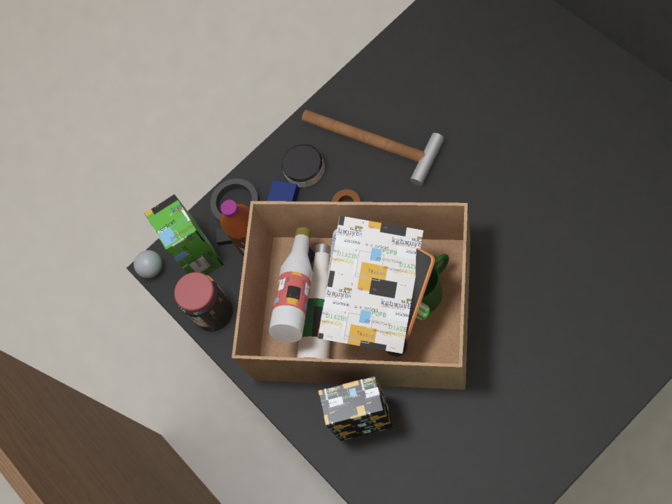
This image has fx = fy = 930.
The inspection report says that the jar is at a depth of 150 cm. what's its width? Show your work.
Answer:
Distance = 150.0 cm, as given
Endpoints: (188, 316), (218, 286)
Apparent size = sqrt((218 - 188)**2 + (316 - 286)**2) = 42 px
Physical size = distance * apparent size / focal length = 150.0 * 42 / 930 = 6.8 cm
